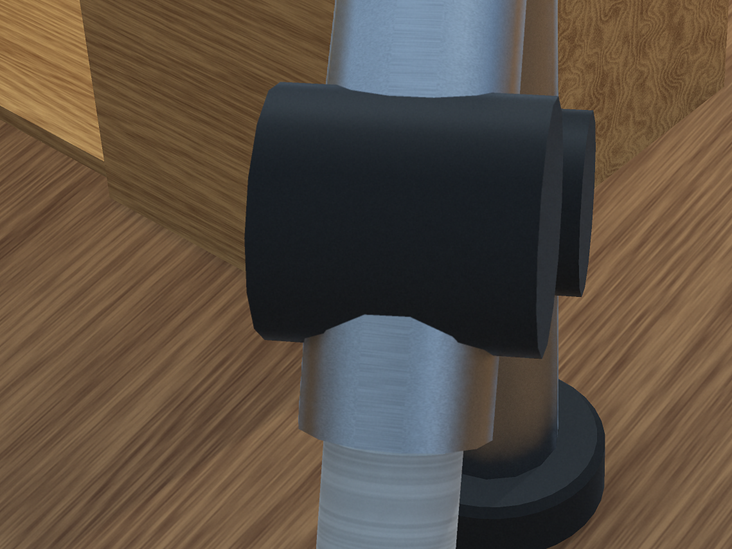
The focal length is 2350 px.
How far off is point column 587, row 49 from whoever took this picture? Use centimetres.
about 130.1 cm
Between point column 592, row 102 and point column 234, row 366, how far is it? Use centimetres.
about 25.5 cm
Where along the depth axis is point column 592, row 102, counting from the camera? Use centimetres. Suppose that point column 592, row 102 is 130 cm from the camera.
130 cm
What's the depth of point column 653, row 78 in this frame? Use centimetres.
about 134.1 cm
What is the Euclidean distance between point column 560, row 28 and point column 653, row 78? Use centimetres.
about 11.7 cm
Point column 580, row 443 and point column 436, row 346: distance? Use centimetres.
about 42 cm
